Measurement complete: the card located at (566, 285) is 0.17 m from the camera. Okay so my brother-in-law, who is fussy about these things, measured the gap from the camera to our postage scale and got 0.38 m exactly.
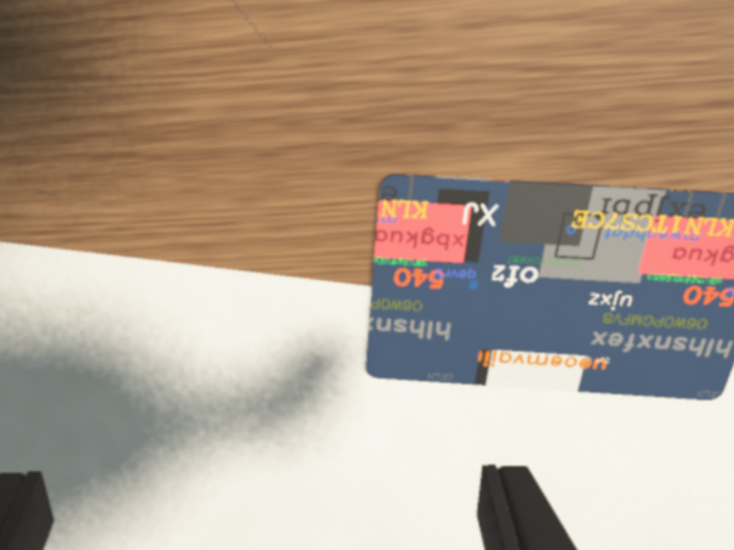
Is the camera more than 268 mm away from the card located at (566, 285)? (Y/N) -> N
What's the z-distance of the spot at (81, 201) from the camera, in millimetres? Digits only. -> 162
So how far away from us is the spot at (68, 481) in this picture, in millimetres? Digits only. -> 202
